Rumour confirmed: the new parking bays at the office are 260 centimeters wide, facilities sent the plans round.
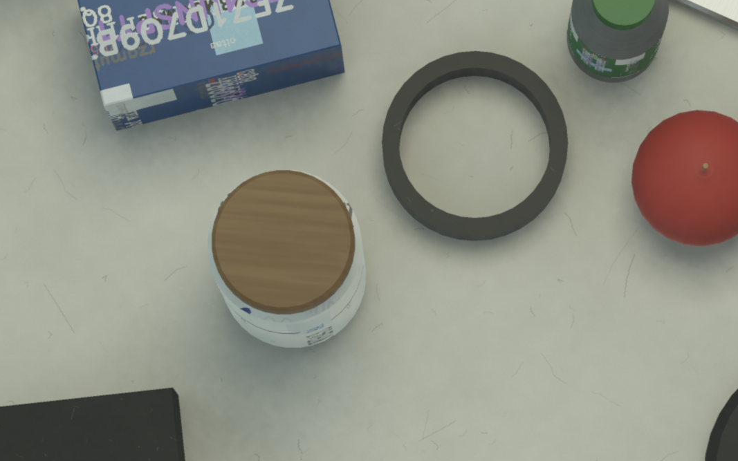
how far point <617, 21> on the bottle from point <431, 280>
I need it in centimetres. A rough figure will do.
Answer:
I get 18 centimeters.
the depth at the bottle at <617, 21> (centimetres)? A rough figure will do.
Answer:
The bottle at <617, 21> sits about 181 centimeters away.
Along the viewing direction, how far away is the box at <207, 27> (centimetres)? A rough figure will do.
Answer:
I'd say 185 centimeters.
